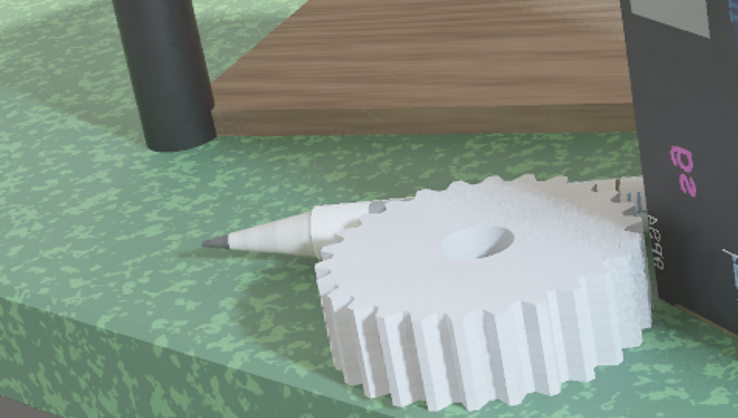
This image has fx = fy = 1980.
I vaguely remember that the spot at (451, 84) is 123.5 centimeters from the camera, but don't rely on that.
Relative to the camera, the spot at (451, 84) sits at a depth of 44.9 centimeters.
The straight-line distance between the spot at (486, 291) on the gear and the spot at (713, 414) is 4.2 centimeters.
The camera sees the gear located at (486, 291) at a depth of 32.6 centimeters.
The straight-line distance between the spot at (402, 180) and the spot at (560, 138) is 3.6 centimeters.
